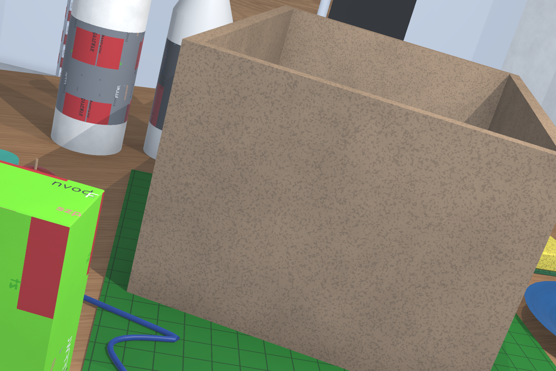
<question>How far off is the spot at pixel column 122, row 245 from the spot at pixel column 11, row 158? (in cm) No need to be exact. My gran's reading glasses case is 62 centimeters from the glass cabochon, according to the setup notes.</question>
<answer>Measured point to point, the spot at pixel column 11, row 158 and the spot at pixel column 122, row 245 are 22 centimeters apart.</answer>
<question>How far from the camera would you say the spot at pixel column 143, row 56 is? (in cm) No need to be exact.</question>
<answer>Relative to the camera, the spot at pixel column 143, row 56 sits at a depth of 337 centimeters.</answer>
